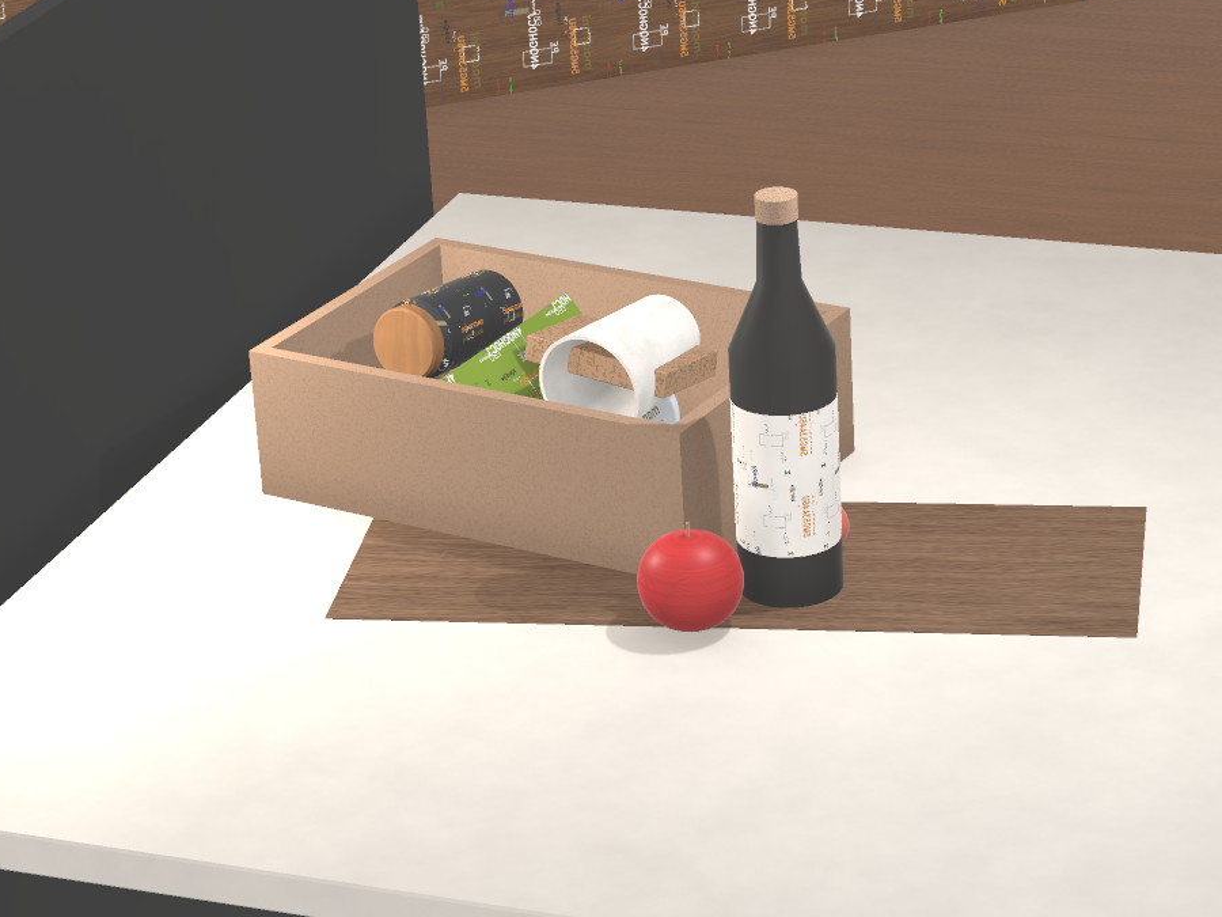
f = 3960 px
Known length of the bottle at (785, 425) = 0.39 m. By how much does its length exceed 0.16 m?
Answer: 0.23 m
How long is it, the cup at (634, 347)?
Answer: 0.16 m
